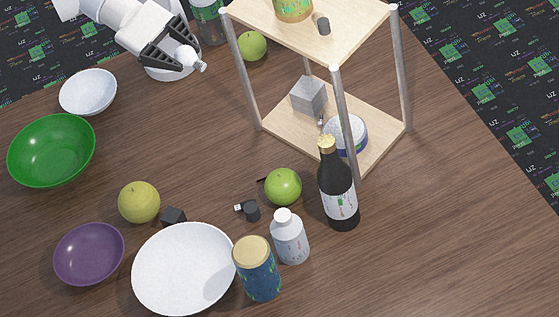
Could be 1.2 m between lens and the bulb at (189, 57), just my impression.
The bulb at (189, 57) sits 1.64 m from the camera.
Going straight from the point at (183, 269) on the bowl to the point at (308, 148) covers 0.33 m.
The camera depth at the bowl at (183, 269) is 1.85 m.
